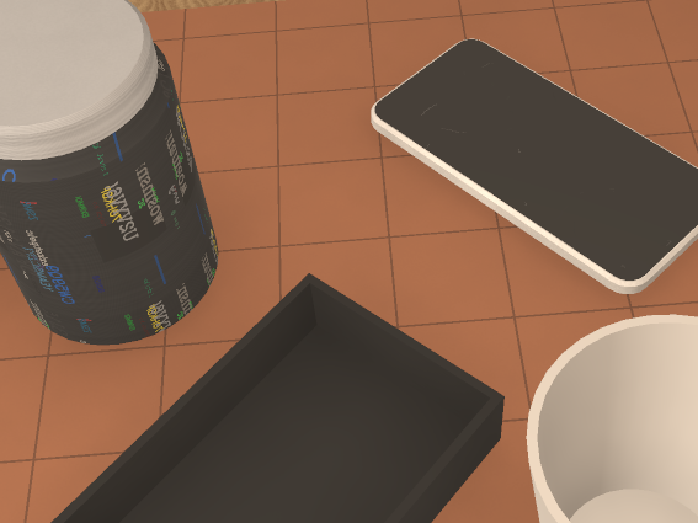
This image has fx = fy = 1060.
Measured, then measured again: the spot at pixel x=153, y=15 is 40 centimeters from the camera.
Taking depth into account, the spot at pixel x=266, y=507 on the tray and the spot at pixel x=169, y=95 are 11 centimeters apart.
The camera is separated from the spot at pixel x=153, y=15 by 40 centimeters.
